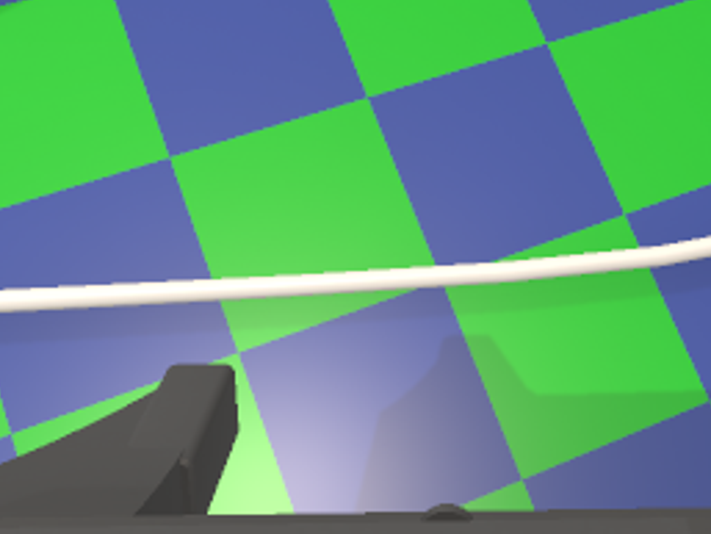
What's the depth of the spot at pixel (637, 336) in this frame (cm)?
Around 26 centimetres

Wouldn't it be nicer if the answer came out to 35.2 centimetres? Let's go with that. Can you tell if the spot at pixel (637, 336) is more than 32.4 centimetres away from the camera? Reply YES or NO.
NO

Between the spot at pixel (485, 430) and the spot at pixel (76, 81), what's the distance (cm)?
Around 10.5 centimetres

